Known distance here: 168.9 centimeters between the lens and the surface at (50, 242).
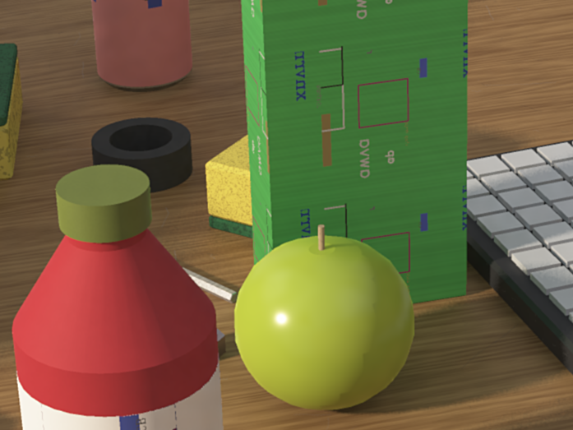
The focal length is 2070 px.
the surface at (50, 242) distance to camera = 168.9 centimeters
